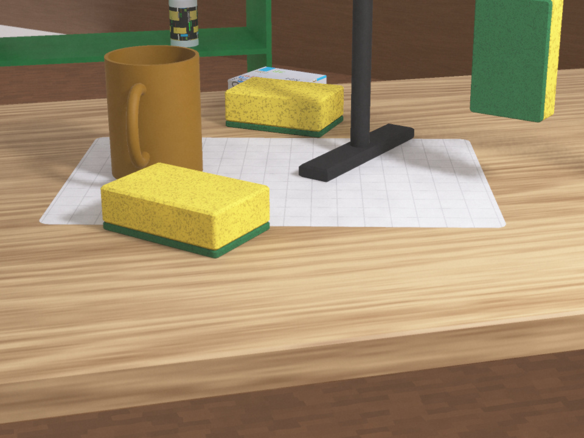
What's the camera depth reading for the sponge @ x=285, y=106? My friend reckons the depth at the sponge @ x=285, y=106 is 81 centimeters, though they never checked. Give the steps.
Actual span ≈ 12.2 cm
Edge pixels: (225, 101), (343, 112)
Span in pixels = √((343 − 225)² + (112 − 101)²) = 119 px
Focal length ≈ 1060 px
Depth = focal length × actual span ÷ span in pixels = 1060 × 12.2 ÷ 119 = 108.7 cm
